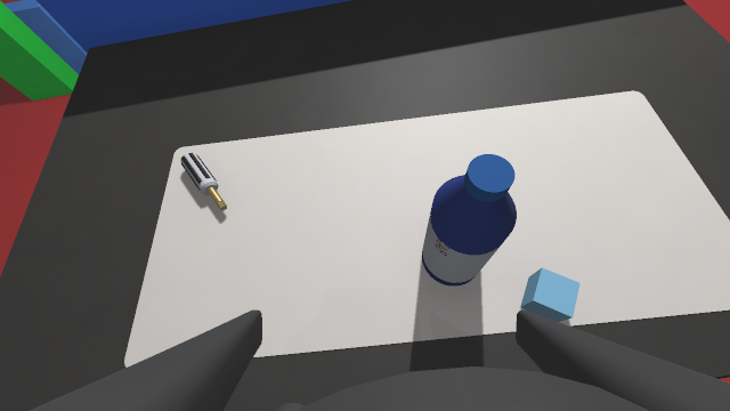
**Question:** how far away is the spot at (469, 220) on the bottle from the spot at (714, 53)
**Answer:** about 21.9 inches

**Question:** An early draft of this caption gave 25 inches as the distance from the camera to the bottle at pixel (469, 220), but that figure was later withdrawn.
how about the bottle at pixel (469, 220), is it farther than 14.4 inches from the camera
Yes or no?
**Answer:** no

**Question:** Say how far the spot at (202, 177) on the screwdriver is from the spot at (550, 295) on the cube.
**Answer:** about 16.6 inches

